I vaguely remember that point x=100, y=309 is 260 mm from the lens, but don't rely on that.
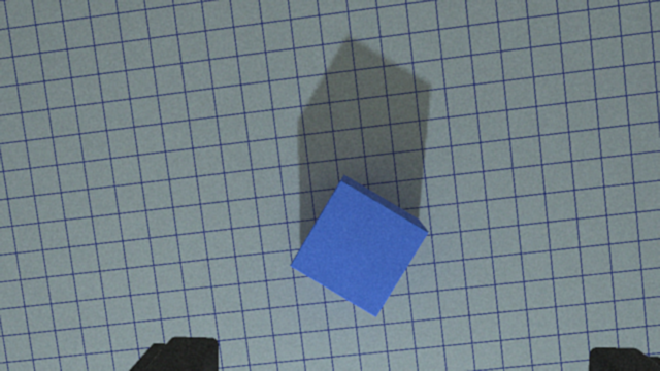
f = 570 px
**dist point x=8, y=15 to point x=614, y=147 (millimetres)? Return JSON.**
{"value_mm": 300}

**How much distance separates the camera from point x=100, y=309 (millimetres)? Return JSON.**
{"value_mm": 290}

